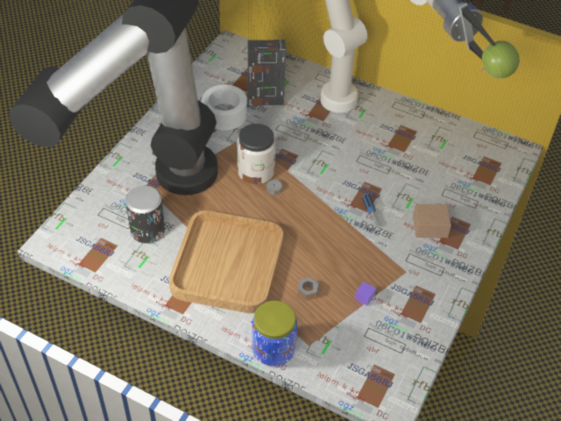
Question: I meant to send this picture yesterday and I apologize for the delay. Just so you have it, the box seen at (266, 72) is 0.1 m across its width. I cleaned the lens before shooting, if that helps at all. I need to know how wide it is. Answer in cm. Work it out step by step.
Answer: Actual span = 10.0 cm (given)
No estimate is needed, so the answer is 10.0 cm.
